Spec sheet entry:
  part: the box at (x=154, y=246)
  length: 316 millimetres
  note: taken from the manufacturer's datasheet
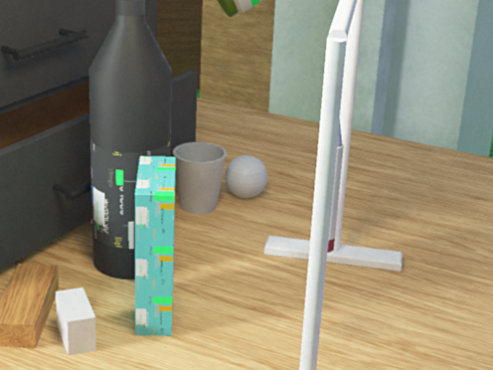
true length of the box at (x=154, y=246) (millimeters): 316
